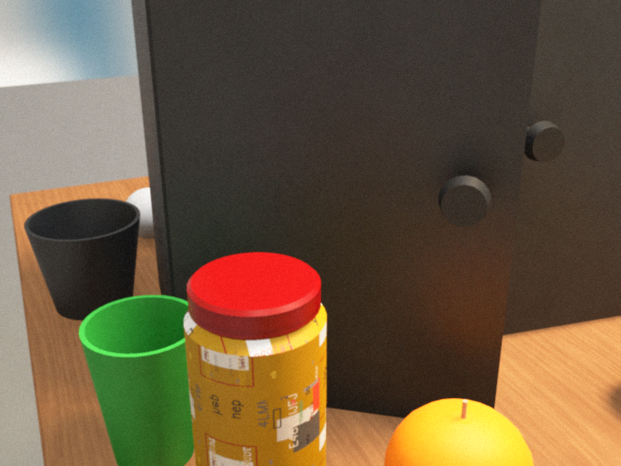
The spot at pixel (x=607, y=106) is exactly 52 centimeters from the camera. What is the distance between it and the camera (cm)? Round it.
52 centimeters

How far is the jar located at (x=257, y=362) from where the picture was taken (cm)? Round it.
32 centimeters

